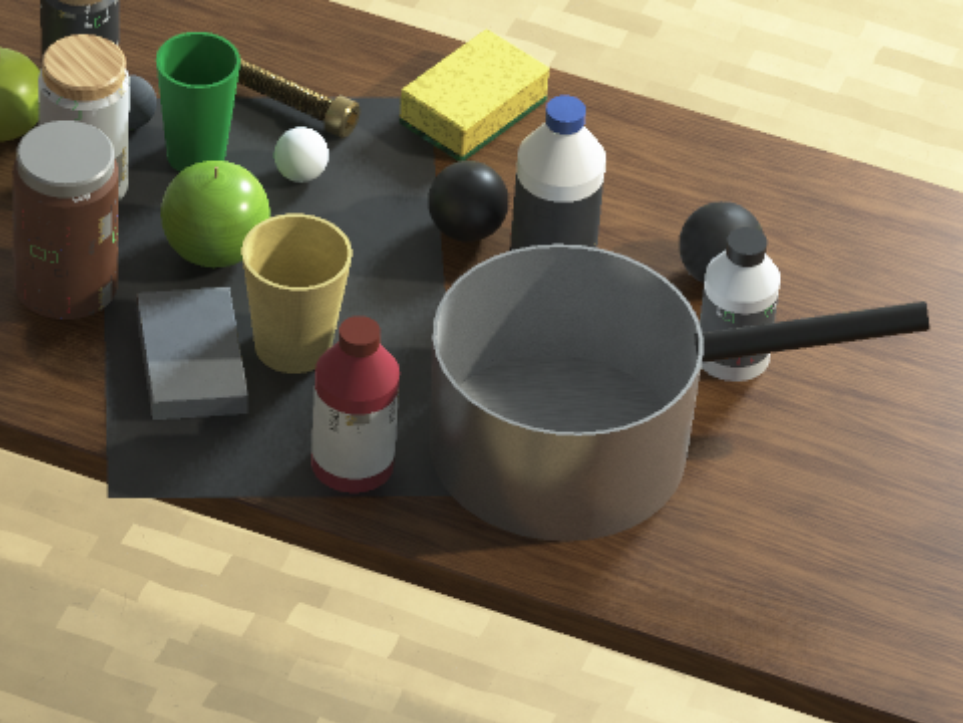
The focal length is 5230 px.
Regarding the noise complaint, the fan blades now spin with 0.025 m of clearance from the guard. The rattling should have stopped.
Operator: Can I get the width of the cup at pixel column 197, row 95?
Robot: 0.06 m
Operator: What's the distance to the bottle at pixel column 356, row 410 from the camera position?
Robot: 3.83 m
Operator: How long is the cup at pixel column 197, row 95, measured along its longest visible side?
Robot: 0.1 m
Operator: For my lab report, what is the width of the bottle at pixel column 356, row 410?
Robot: 0.06 m
